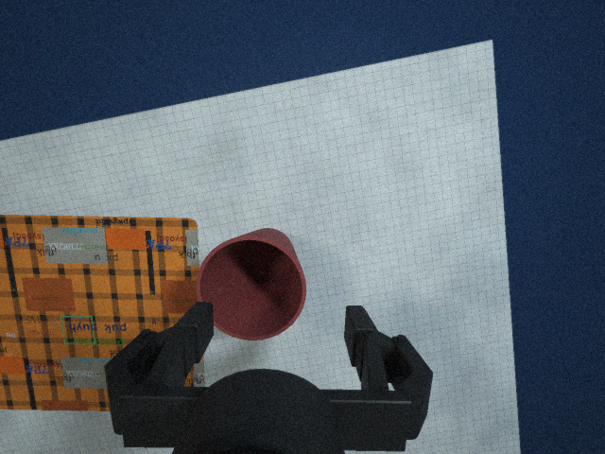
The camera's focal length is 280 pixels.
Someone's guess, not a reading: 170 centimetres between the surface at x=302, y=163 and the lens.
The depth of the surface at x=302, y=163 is 28.8 centimetres.
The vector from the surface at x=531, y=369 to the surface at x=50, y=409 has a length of 180.8 centimetres.
